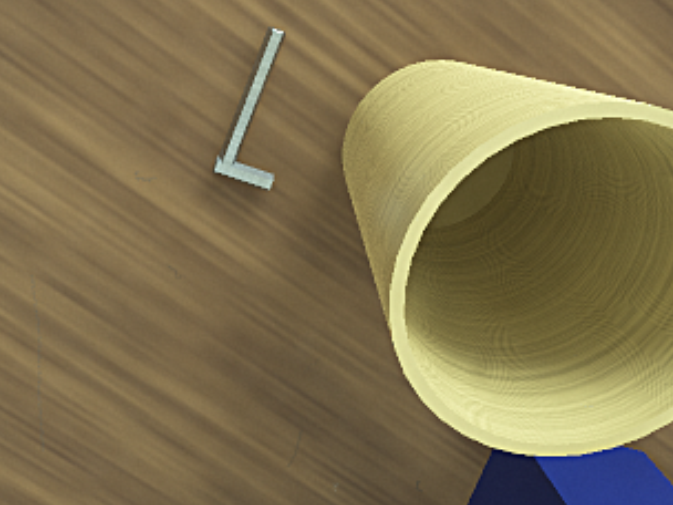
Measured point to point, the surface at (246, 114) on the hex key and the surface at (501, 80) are 8 cm apart.
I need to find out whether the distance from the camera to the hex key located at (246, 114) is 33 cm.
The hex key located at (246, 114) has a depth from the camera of 31 cm.
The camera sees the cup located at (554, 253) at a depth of 30 cm.
